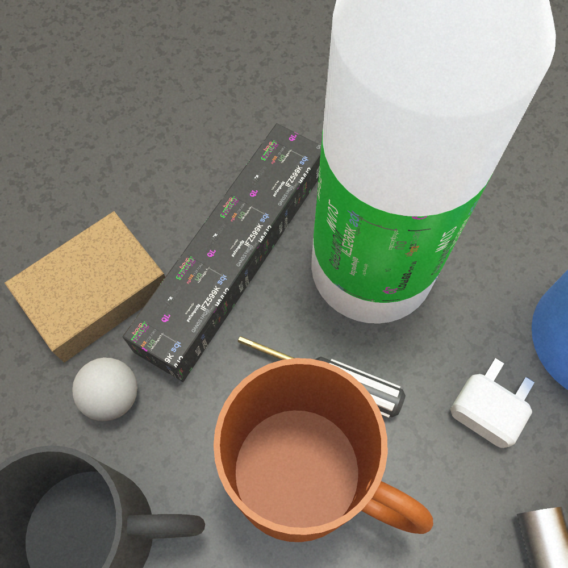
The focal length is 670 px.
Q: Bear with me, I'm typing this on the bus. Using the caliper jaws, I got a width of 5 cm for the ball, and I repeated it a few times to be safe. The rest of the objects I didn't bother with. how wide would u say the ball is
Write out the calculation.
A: True size: about 5.0 cm (given)
Answer: 5.0 cm
